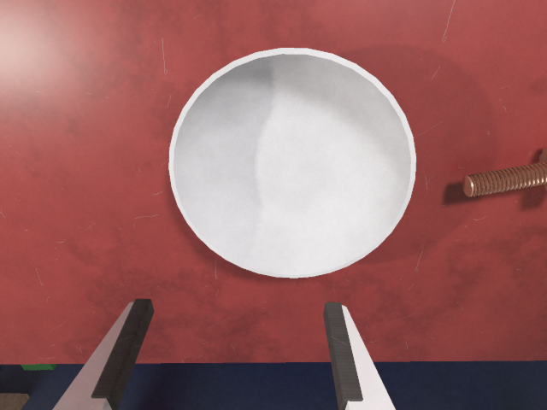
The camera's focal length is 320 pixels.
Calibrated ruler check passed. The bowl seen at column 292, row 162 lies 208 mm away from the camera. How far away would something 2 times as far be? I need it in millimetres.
416 mm
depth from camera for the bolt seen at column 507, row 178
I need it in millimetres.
185 mm
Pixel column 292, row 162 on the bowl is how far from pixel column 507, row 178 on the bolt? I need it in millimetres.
126 mm
